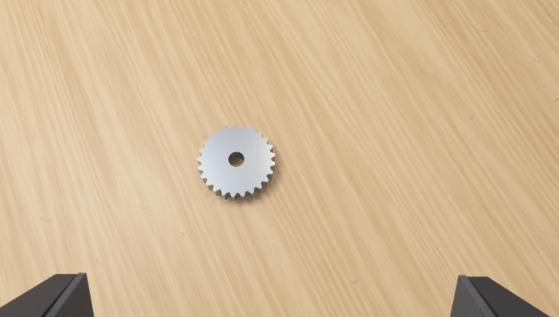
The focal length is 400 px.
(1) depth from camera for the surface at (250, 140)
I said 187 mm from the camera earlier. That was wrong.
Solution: ~196 mm
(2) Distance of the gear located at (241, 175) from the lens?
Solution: ~189 mm
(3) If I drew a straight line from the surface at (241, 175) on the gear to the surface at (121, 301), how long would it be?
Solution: ~76 mm
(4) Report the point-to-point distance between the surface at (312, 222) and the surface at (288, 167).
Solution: ~30 mm
